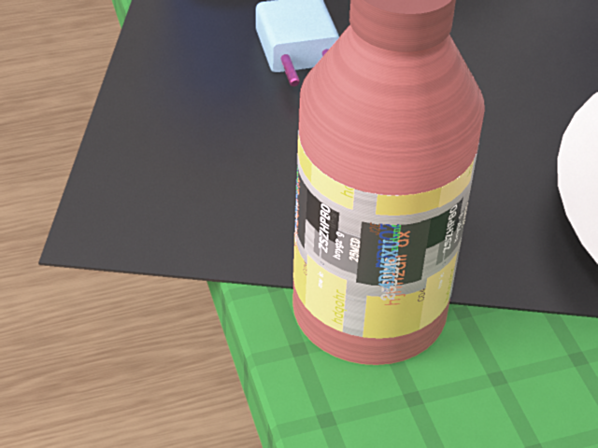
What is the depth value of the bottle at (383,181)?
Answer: 34.7 cm
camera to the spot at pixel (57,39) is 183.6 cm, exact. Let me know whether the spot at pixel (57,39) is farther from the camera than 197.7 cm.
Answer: no
